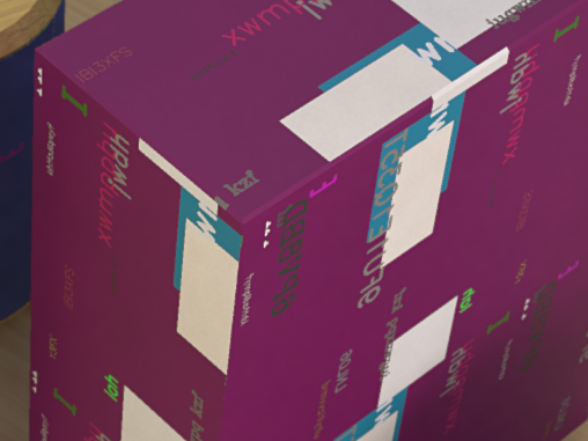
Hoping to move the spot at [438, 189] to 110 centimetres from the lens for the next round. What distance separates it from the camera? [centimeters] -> 52 centimetres
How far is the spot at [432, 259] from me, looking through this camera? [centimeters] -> 54 centimetres
